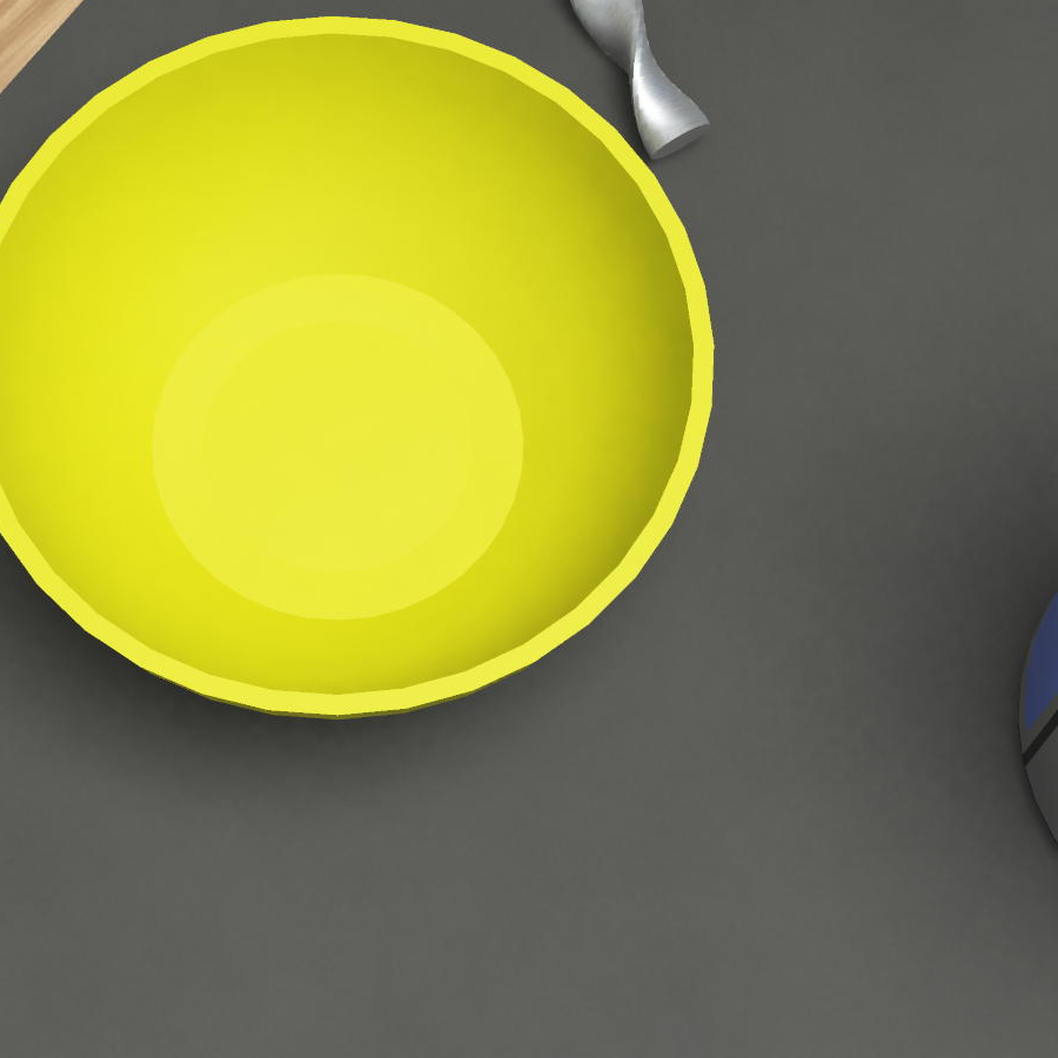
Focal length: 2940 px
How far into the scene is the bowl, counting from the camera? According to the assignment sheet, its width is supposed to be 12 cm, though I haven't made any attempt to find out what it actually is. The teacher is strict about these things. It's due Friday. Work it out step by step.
Real size ≈ 11.2 cm
Opposite edges: (76, 623), (590, 108)
Apparent size = √((590 − 76)² + (623 − 108)²) = 728 px
Depth = focal length × real size ÷ apparent size = 2940 × 11.2 ÷ 728 = 45.2 cm
